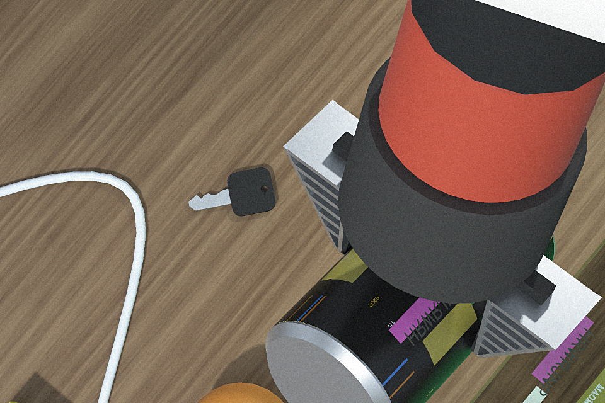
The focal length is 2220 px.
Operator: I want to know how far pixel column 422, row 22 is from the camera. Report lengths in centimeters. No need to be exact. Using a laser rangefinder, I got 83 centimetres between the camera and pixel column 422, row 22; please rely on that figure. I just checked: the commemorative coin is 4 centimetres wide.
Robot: No need to estimate: it's 83 centimetres.
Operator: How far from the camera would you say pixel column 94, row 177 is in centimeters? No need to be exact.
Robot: It's 137 centimetres away.
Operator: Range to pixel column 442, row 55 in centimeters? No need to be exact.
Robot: That's 83 centimetres.
